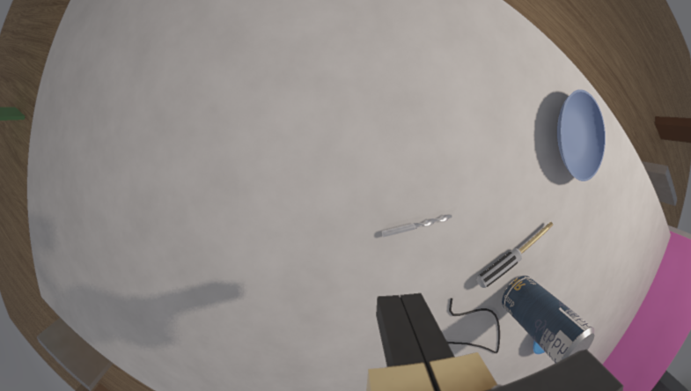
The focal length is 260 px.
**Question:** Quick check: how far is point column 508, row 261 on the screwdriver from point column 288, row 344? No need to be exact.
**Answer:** Approx. 28 cm

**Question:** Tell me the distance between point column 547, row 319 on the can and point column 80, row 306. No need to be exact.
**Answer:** Approx. 70 cm

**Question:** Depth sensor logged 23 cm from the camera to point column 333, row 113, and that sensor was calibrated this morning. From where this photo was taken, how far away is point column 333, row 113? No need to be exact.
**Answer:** 23 cm

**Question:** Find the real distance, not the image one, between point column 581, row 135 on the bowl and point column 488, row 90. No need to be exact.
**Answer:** Approx. 17 cm

